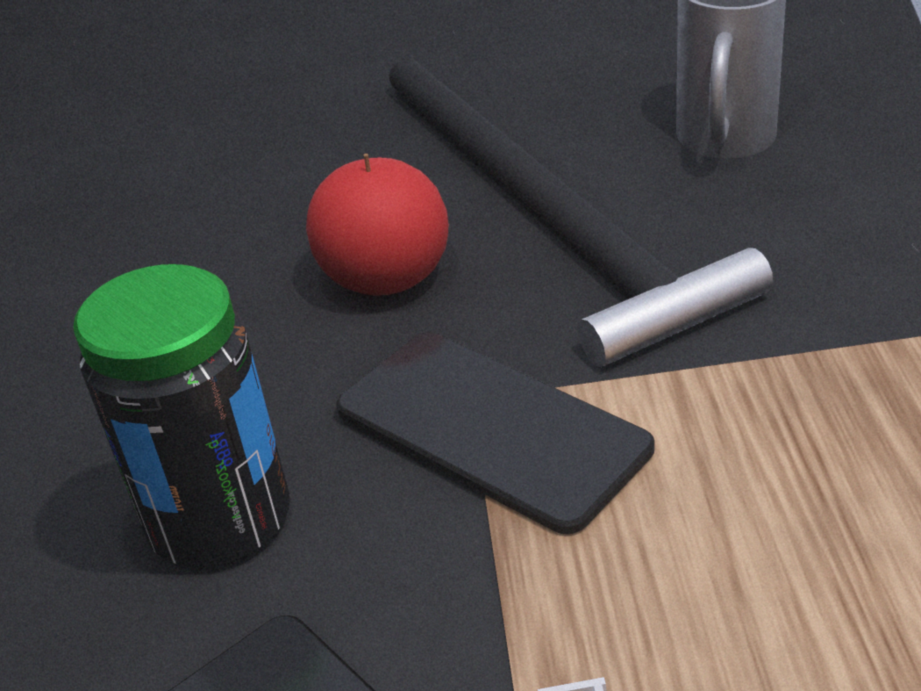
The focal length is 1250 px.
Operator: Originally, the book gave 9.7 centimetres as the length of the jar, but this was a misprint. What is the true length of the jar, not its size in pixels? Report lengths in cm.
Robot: The overall length of the jar works out to 13.4 centimetres.
